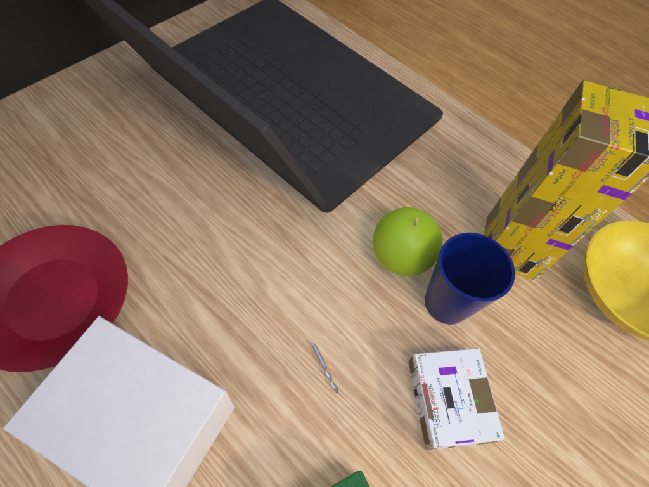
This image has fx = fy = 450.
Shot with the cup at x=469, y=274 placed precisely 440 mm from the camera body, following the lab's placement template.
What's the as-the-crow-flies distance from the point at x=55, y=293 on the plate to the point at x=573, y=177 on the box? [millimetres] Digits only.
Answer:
464
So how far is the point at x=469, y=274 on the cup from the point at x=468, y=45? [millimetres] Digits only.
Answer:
1376
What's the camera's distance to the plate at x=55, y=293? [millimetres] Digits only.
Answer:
429
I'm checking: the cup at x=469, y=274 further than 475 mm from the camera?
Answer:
no
